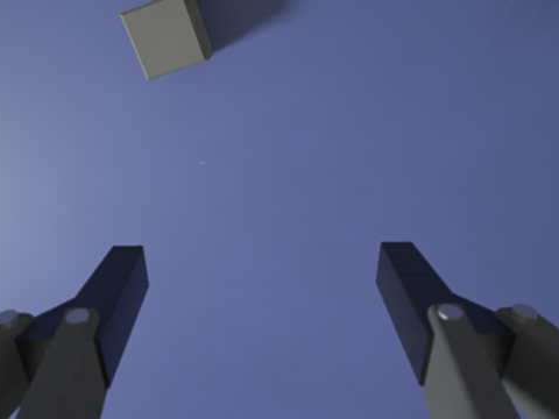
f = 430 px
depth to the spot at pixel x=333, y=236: 9.6 inches.
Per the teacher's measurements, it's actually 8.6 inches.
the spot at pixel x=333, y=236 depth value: 8.6 inches.
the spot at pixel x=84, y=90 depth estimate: 7.1 inches.
